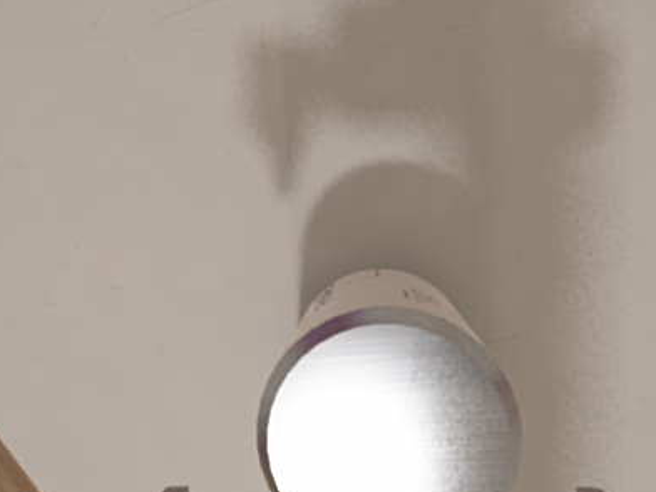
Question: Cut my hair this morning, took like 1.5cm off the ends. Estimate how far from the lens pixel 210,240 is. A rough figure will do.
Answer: About 29cm

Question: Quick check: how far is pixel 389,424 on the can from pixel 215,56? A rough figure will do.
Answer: About 18cm

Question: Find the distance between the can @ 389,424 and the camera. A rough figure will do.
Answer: About 18cm

